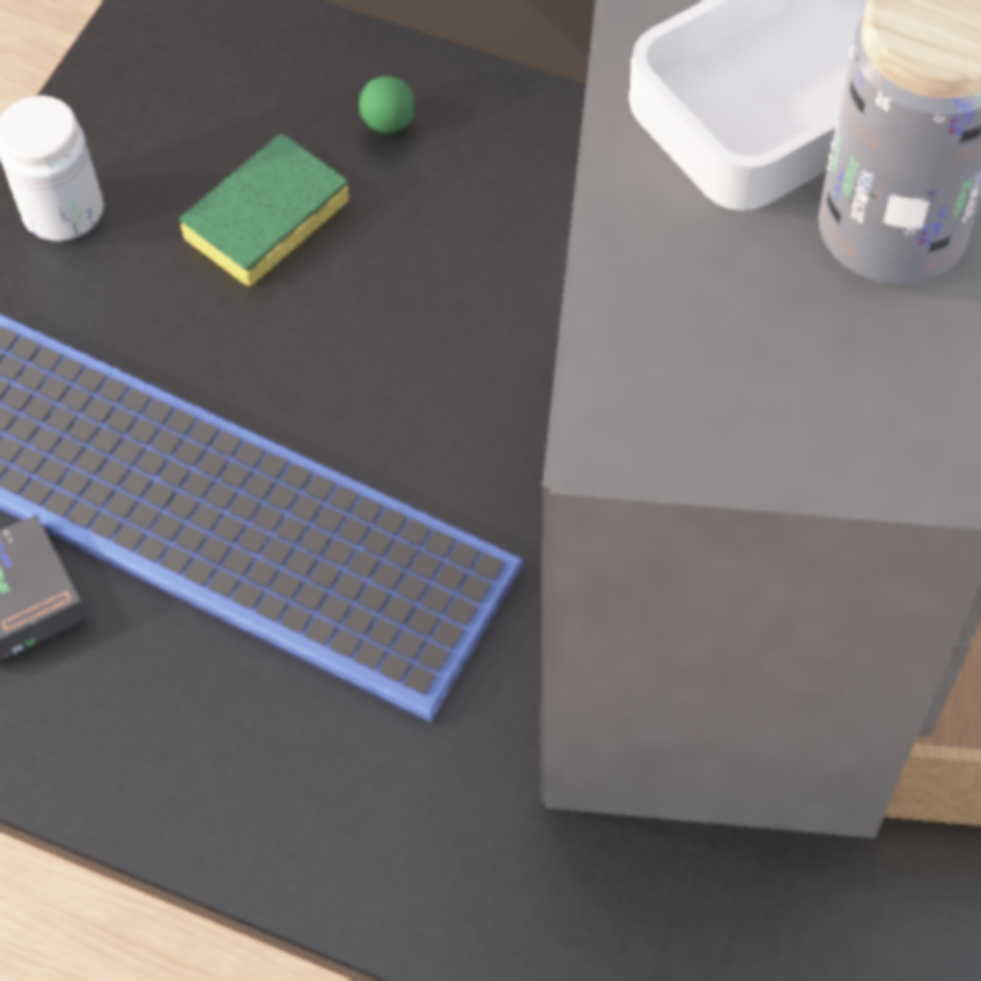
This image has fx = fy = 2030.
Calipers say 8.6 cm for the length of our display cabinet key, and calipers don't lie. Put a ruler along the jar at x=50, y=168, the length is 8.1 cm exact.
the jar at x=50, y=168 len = 8.1 cm.
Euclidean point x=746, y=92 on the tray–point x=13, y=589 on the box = 45.9 cm.
